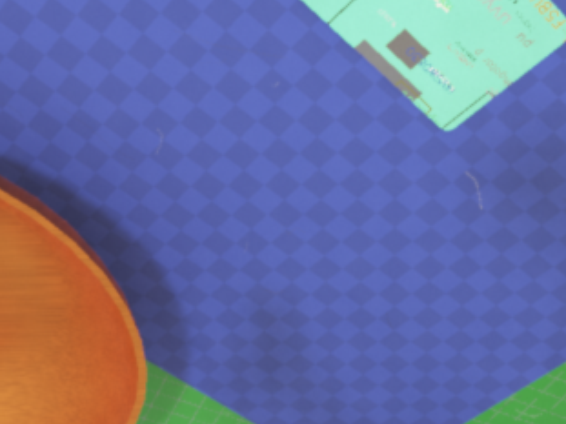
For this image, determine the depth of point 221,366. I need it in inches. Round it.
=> 14 inches, roughly.
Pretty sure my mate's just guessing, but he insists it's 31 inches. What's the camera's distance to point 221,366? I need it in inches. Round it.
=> About 14 inches from the camera.
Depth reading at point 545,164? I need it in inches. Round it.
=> 11 inches, roughly.
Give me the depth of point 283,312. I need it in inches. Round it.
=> It's about 13 inches away.
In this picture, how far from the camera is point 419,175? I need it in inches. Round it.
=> Roughly 11 inches.
